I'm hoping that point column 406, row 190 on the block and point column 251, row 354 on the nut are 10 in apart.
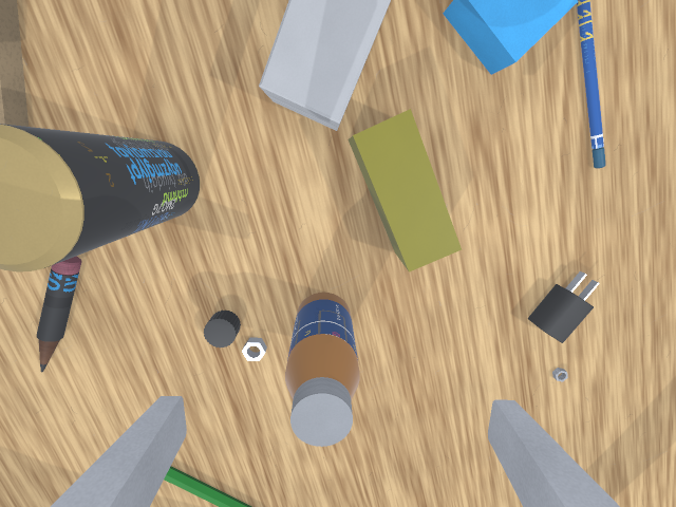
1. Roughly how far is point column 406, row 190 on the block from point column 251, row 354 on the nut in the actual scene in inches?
About 6.9 in
